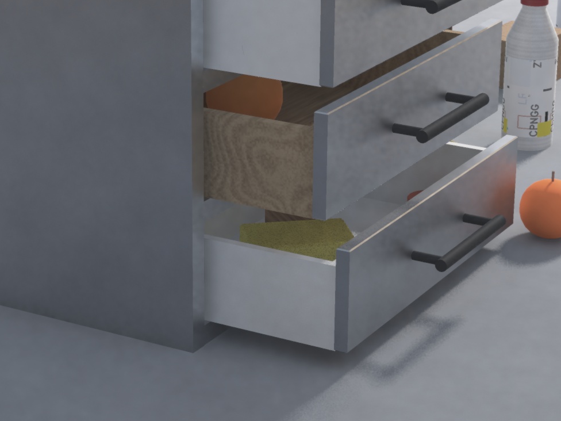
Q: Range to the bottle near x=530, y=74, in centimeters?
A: About 198cm
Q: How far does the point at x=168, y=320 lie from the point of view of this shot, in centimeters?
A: About 151cm
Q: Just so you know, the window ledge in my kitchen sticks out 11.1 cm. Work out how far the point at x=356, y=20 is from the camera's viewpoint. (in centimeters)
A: About 141cm
